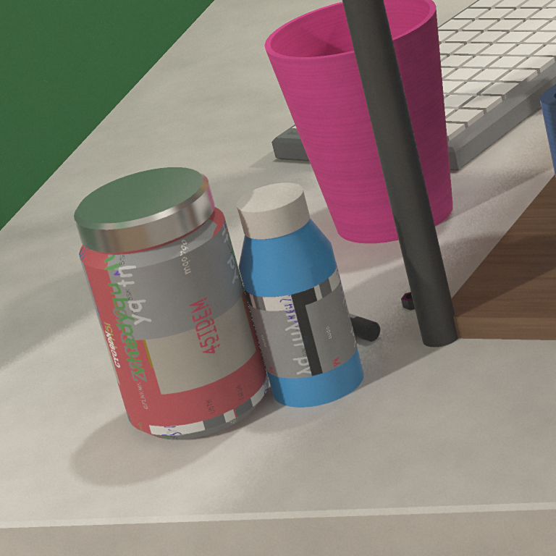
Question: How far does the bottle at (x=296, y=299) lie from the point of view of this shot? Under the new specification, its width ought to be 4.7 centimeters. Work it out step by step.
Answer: Actual size ≈ 4.2 cm
Opposite edges: (249, 306), (341, 282)
Apparent size = √((341 − 249)² + (306 − 282)²) = 95 px
Focal length ≈ 2090 px
Depth = focal length × actual size ÷ apparent size = 2090 × 4.2 ÷ 95 = 92.4 cm
